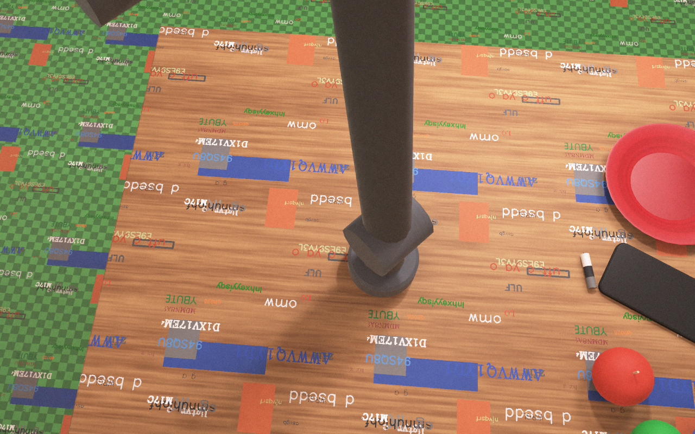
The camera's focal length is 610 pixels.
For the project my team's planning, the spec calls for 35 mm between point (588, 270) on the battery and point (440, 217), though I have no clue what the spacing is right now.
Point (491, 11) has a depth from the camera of 1777 mm.
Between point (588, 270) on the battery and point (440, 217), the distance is 192 mm.
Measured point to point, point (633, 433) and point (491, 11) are 1395 mm apart.
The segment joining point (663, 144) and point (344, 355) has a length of 505 mm.
